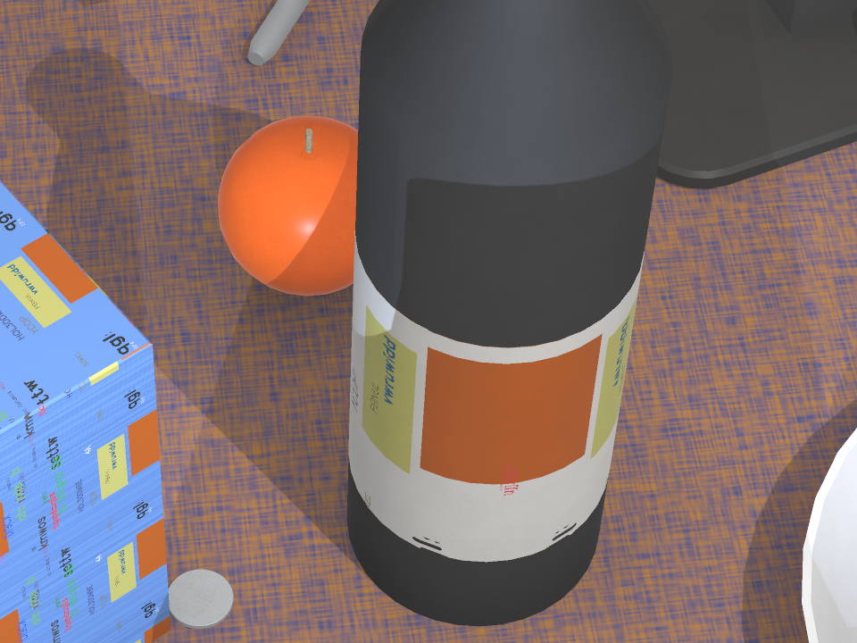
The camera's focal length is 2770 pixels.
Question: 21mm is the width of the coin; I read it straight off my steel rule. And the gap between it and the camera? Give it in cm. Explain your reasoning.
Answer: Actual span = 2.1 cm (from the question)
Edge pixels: (169, 600), (233, 596)
Apparent span = sqrt((233 - 169)^2 + (600 - 596)^2) = 64 px
Depth = focal length * actual span / apparent span = 2770 * 2.1 / 64 = 90.9 cm
